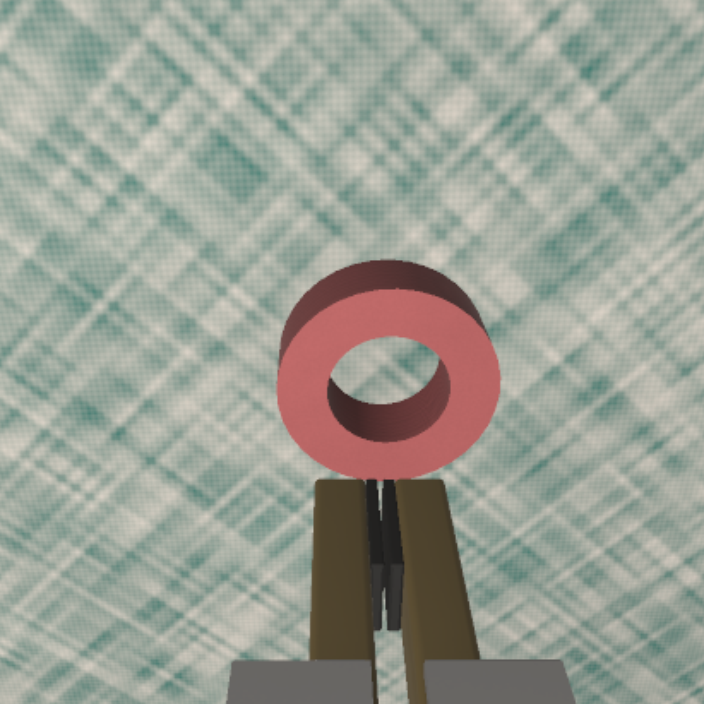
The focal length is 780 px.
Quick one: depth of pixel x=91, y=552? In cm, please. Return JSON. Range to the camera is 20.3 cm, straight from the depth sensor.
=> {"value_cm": 20.3}
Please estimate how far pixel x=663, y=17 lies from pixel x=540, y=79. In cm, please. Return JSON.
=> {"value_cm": 2.5}
